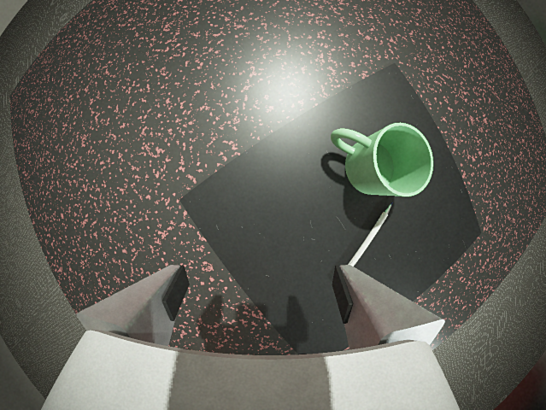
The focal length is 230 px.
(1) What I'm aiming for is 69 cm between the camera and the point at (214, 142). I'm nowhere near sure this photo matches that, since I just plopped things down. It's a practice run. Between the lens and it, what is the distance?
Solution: Approximately 28.7 cm
